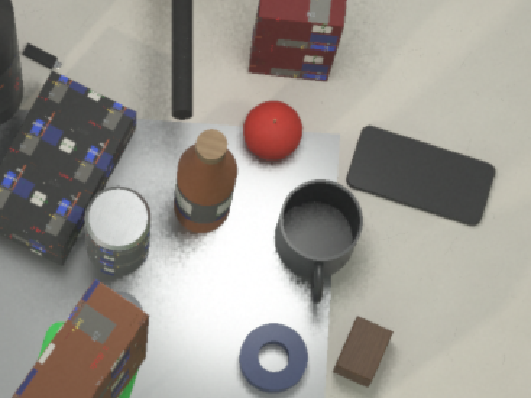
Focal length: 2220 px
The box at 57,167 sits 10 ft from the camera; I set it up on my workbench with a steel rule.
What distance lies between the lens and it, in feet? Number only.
10

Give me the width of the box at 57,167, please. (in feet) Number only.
0.5

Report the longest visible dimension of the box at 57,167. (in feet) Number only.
0.8

